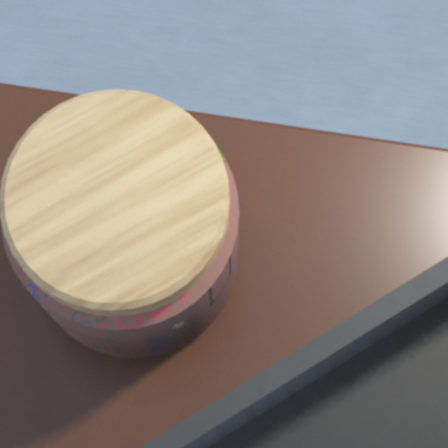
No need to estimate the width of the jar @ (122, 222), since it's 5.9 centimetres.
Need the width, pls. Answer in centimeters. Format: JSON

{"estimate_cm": 5.9}

